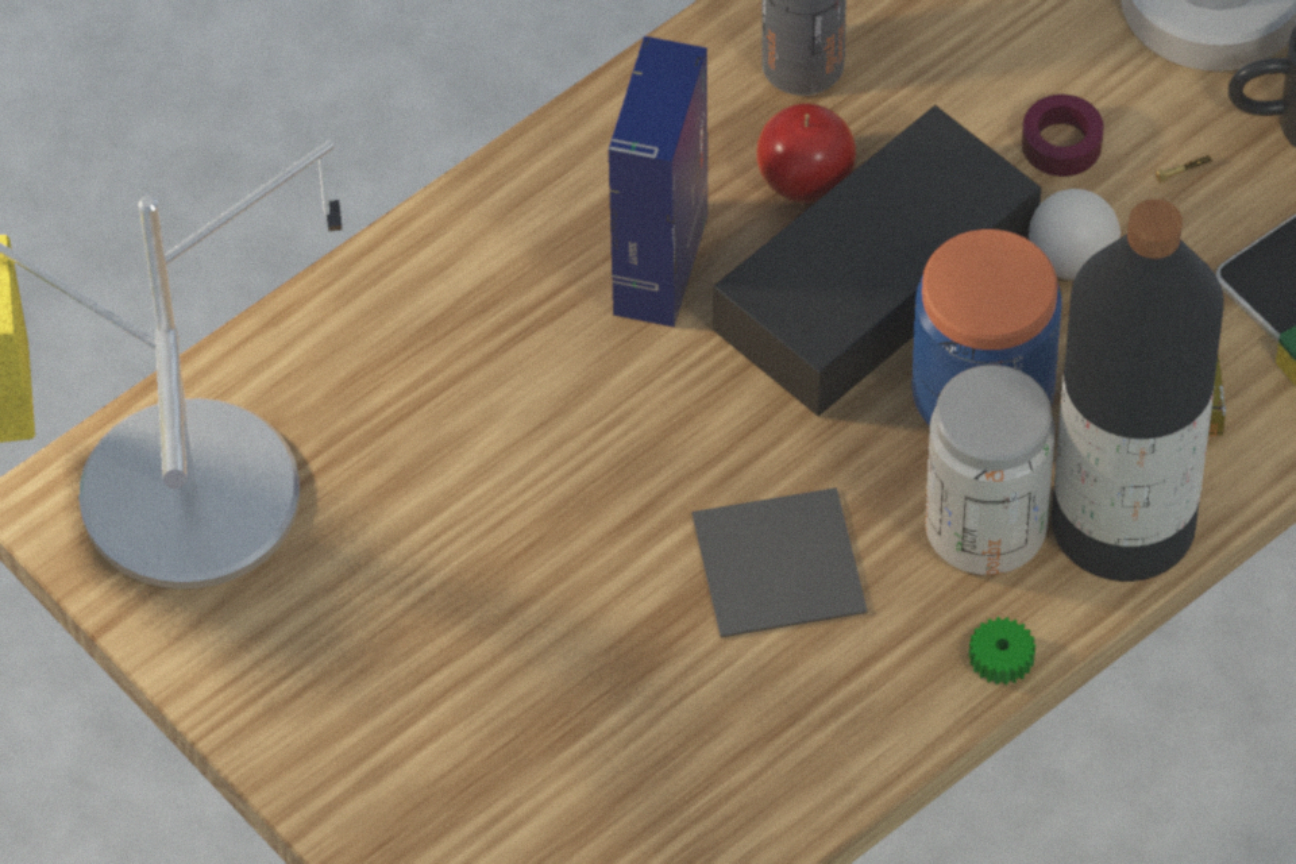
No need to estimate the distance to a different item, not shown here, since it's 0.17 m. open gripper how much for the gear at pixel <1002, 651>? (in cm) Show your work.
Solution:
Depth ≈ 338.9 cm
Edges: (969, 651), (1034, 651)
Apparent size = 1034 - 969 = 65 px
Focal length ≈ 5690 px
Actual size = depth · apparent size / focal length = 338.9 · 65 / 5690 = 3.9 cm
